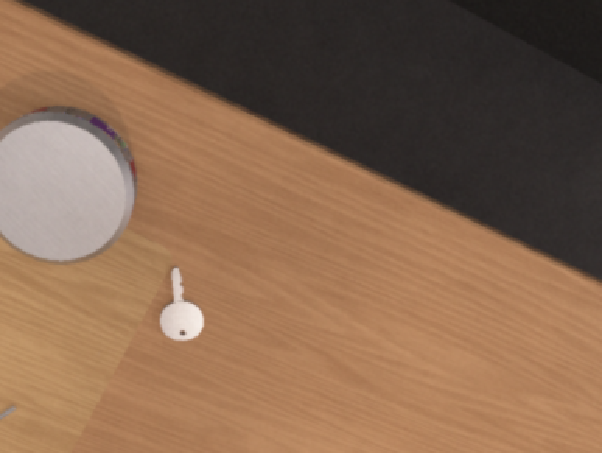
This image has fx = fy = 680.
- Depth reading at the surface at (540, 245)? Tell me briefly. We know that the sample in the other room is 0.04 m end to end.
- Roughly 1.489 m from the viewpoint.
